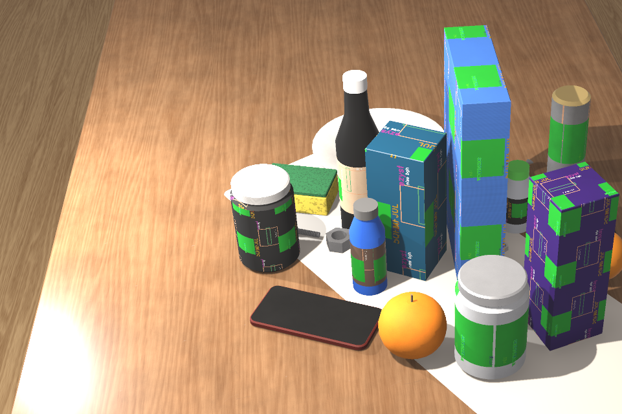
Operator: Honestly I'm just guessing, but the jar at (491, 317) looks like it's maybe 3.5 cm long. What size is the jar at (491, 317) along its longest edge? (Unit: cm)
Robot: ~14.2 cm.
